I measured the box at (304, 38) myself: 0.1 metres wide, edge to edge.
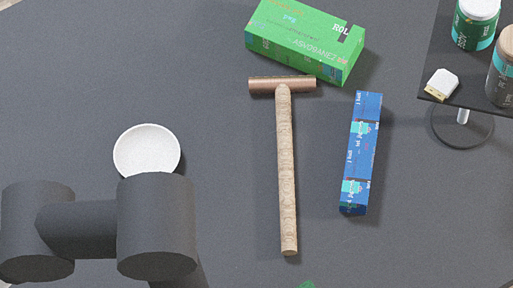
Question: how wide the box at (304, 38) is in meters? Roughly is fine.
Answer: No need to estimate: it's 0.1 metres.

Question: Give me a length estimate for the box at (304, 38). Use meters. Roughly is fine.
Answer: 0.2 metres.

